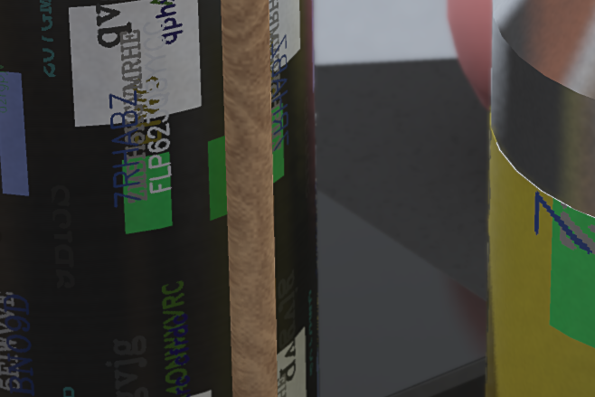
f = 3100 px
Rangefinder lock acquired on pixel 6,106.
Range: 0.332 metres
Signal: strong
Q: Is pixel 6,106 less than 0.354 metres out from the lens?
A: Yes
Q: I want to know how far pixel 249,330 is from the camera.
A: 0.315 metres
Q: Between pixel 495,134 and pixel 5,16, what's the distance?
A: 0.056 metres
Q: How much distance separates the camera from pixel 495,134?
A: 0.342 metres
